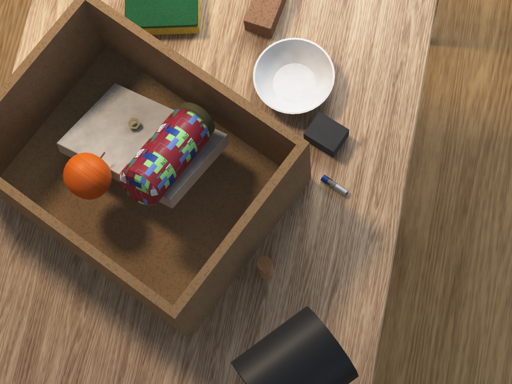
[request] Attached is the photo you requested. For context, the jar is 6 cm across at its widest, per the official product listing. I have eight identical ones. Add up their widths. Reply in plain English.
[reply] That would be 48 cm.
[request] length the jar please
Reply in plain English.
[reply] The overall length of the jar works out to 15 cm.
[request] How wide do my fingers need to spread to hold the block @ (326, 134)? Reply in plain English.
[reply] The span of the block @ (326, 134) from edge to edge is 5 cm.
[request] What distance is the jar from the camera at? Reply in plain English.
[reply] The range from the camera to the jar is 145 cm.
